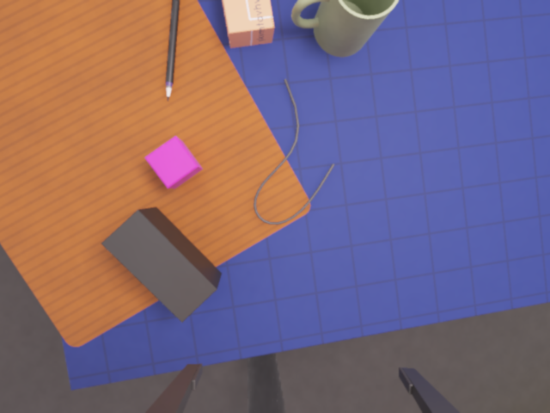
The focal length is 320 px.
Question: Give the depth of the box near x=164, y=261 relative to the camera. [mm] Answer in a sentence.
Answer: In camera coordinates, the box near x=164, y=261 has a depth of 347 mm.

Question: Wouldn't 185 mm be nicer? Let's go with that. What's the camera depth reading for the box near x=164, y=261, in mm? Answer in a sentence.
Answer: In camera coordinates, the box near x=164, y=261 has a depth of 347 mm.

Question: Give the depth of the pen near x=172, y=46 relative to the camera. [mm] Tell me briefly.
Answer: The camera depth at the pen near x=172, y=46 is 400 mm.

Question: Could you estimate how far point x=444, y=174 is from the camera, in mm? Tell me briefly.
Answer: The camera is separated from point x=444, y=174 by 449 mm.

